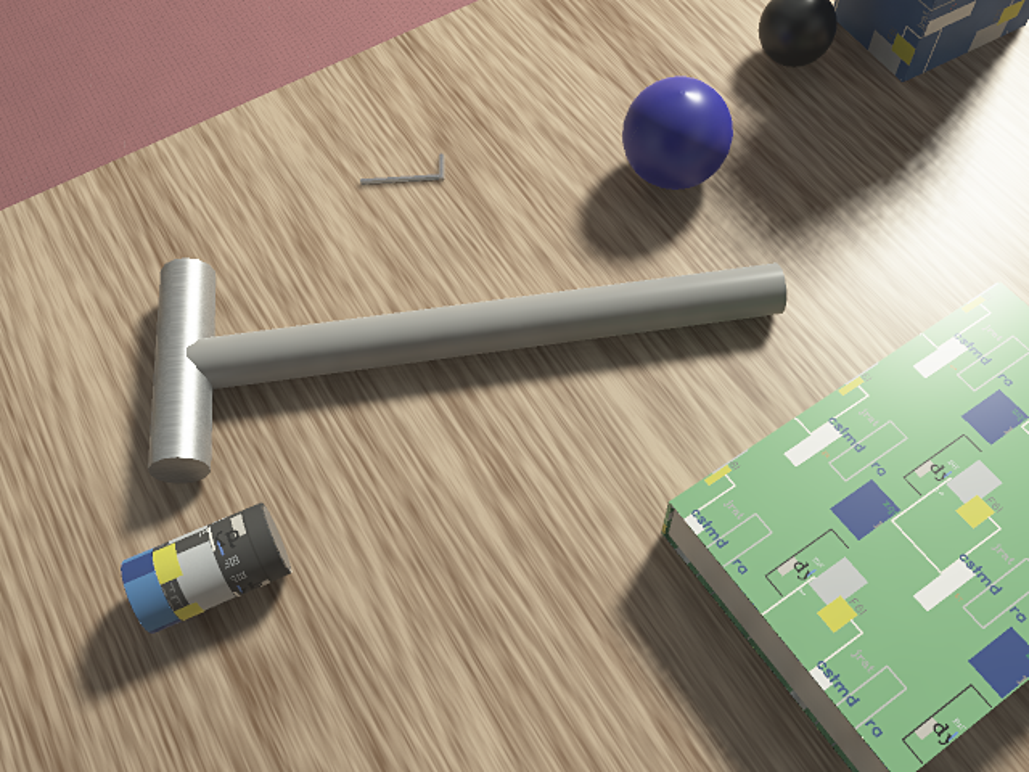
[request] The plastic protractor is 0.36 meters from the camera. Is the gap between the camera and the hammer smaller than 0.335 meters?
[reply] Nope.
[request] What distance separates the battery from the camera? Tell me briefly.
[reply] Looks like 0.397 meters.
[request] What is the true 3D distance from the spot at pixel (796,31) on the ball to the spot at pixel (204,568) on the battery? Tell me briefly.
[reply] About 0.412 meters.
